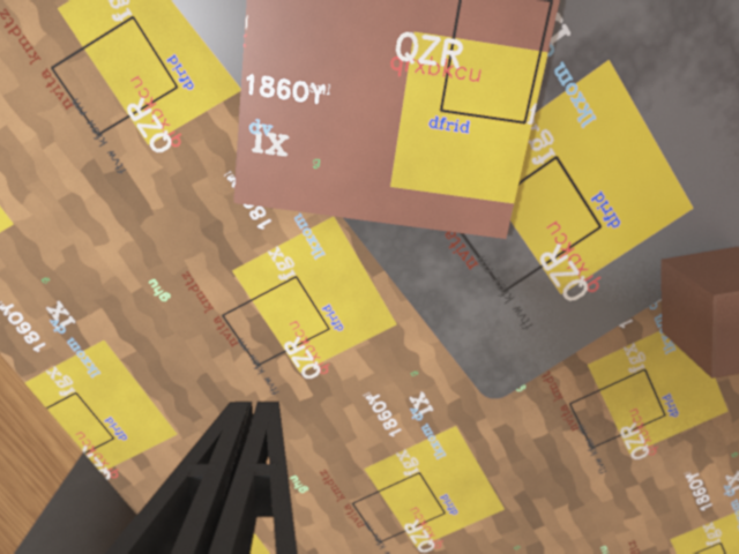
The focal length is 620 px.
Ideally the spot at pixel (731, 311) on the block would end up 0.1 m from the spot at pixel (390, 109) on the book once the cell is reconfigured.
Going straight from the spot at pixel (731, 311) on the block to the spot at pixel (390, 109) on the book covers 0.19 m.
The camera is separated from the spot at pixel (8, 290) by 0.35 m.
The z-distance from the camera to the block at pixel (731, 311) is 0.3 m.
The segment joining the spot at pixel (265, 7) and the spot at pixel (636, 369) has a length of 0.29 m.
